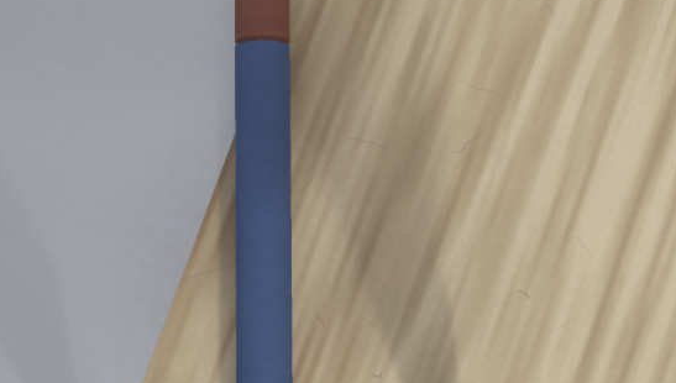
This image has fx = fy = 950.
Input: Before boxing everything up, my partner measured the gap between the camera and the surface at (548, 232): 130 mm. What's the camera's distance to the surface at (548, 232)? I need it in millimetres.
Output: 130 mm
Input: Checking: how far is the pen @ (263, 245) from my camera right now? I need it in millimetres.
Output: around 121 mm
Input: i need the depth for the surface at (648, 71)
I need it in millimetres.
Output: around 133 mm
